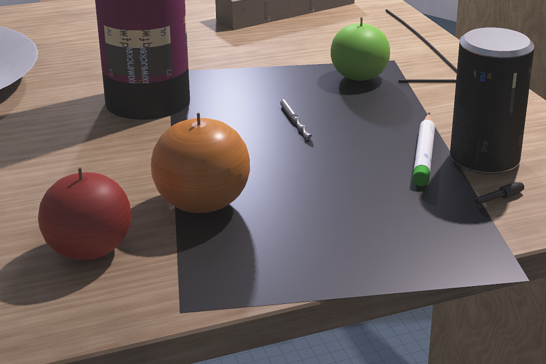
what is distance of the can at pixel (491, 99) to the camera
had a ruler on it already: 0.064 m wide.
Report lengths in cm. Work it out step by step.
Actual span ≈ 6.4 cm (from the question)
Edge pixels: (455, 97), (527, 104)
Apparent span = √((527 - 455)² + (104 - 97)²) = 72 px
Focal length ≈ 930 px
Depth = focal length × actual span / apparent span = 930 × 6.4 / 72 = 82.7 cm
